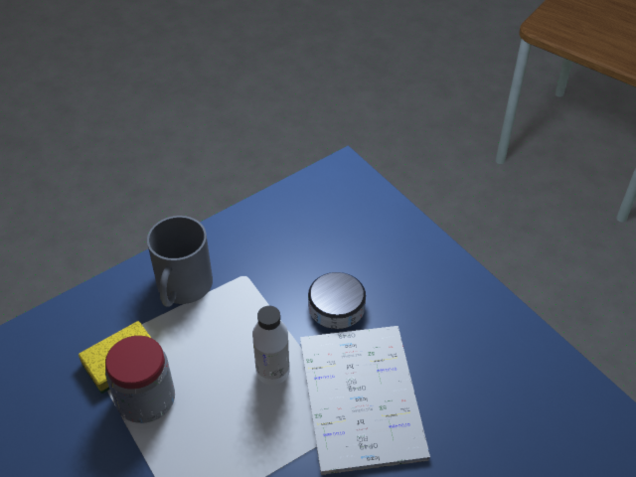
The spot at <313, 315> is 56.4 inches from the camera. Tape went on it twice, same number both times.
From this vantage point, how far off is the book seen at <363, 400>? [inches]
~52.4 inches
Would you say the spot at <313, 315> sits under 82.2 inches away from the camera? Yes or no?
yes
